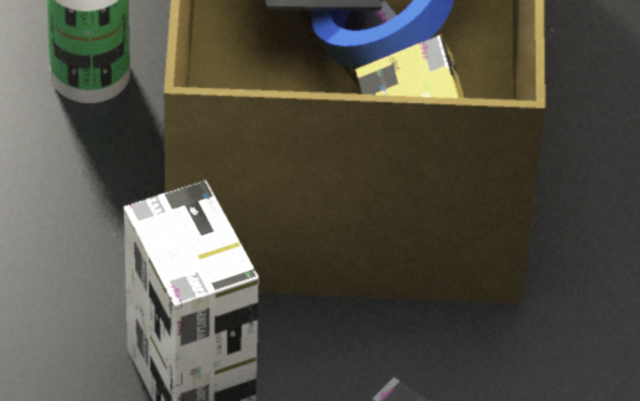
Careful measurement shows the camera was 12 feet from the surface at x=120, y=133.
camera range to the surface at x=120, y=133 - 12 feet
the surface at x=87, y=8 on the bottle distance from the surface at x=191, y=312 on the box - 1.4 feet
